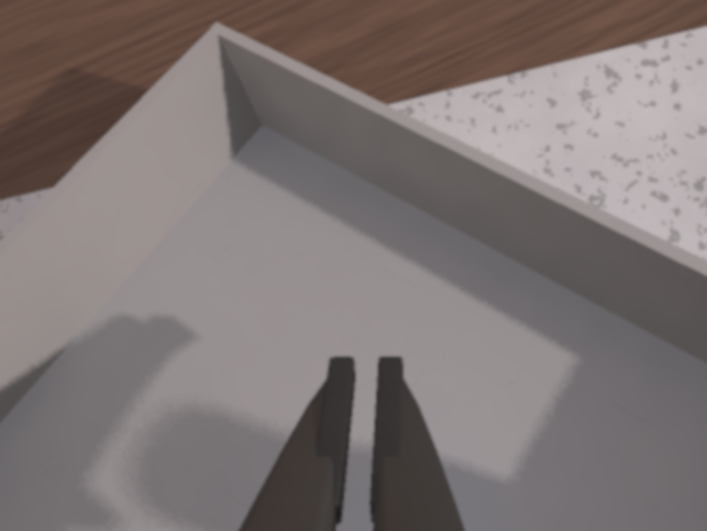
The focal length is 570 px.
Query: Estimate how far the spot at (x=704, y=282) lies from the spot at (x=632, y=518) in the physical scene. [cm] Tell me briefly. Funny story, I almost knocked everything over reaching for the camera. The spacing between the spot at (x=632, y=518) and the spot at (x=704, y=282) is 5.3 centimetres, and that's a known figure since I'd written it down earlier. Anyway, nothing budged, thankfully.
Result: I'll go with the given 5.3 centimetres.
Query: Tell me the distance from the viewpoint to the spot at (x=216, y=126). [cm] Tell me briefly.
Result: 15.9 centimetres from the camera.
